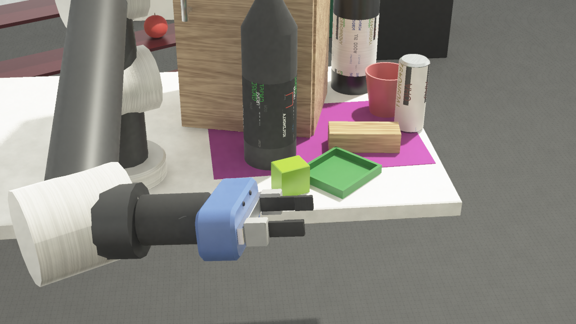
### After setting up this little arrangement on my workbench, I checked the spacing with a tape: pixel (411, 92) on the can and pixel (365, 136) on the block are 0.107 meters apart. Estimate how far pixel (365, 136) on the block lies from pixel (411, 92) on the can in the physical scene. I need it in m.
0.107 meters.

